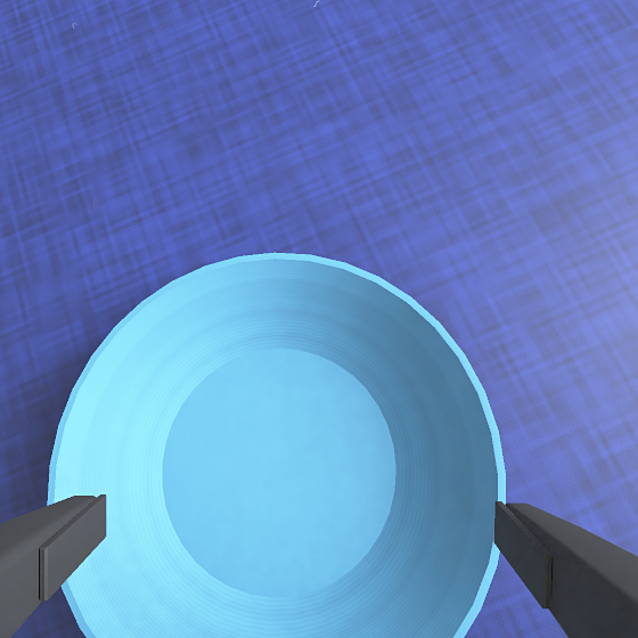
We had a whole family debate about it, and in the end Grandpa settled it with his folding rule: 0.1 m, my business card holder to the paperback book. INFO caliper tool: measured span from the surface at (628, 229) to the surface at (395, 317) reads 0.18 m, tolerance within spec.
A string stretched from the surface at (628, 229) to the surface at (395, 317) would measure 0.18 m.
